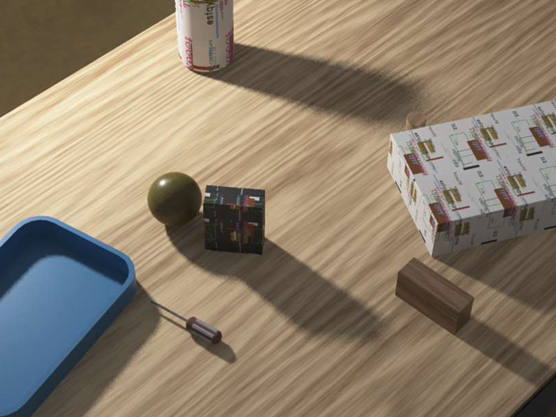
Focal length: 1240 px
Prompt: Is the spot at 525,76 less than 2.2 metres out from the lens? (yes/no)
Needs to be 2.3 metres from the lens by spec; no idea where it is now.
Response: yes

